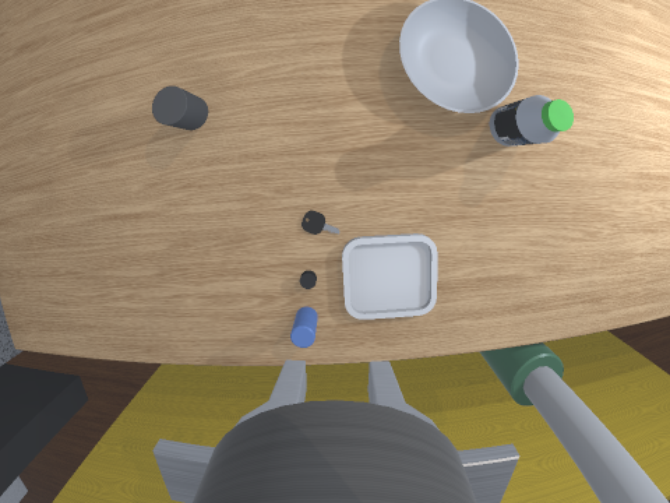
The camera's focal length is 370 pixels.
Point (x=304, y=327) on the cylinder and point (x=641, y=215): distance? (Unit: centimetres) 51 centimetres or so.
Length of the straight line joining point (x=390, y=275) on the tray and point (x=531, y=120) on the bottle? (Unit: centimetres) Roughly 24 centimetres in a straight line.
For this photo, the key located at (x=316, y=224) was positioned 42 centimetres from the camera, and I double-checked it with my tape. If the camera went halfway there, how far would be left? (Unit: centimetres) It works out to 21 centimetres.
